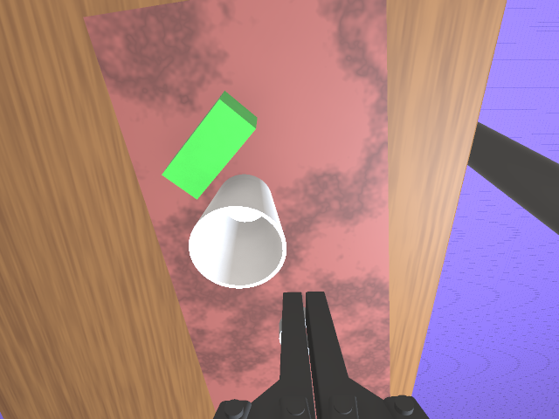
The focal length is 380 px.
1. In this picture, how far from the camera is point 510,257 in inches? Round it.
~57 in
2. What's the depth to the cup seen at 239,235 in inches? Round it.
~14 in
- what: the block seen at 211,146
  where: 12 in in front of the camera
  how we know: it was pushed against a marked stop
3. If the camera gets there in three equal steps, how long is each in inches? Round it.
4 in
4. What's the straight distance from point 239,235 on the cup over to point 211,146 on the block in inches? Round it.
~4 in
